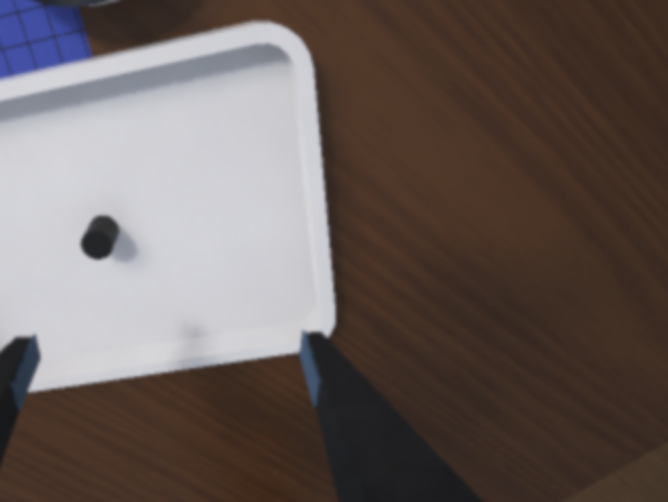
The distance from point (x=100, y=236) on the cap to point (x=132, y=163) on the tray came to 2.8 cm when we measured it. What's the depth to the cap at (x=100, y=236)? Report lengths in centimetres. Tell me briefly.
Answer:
The depth at the cap at (x=100, y=236) is 16 cm.
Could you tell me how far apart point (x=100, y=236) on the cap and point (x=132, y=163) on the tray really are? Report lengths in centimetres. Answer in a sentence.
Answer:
The vector from point (x=100, y=236) on the cap to point (x=132, y=163) on the tray has a length of 2.8 cm.
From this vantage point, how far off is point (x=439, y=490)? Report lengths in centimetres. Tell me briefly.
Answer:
Point (x=439, y=490) sits 8.5 cm from the camera.
